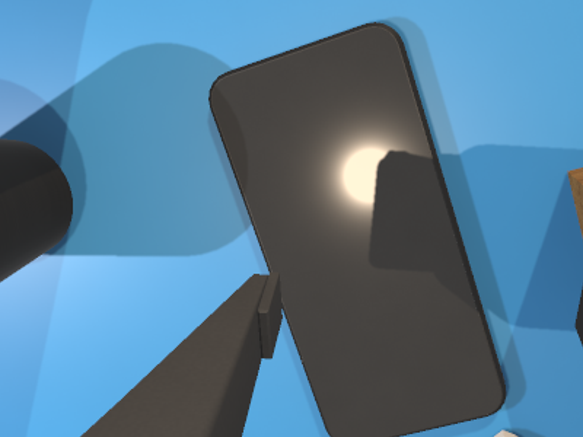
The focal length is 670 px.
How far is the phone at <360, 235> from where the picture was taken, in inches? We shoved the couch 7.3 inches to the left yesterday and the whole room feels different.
Approx. 10.1 inches.
